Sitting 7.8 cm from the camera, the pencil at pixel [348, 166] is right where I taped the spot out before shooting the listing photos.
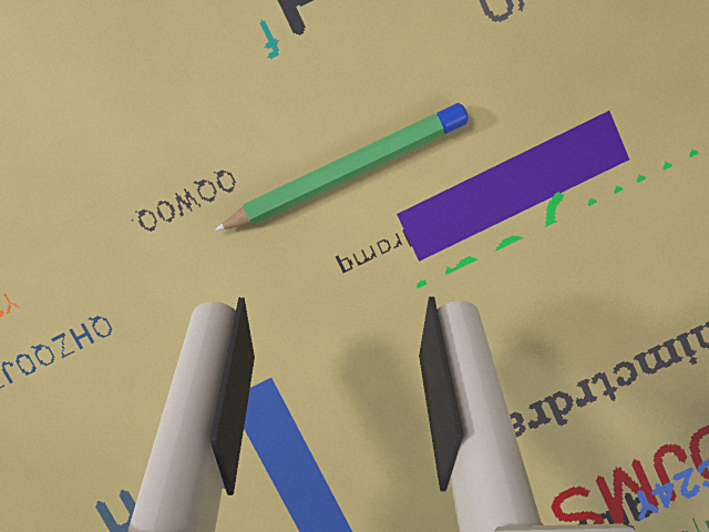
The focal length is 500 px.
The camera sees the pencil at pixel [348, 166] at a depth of 7.8 cm.
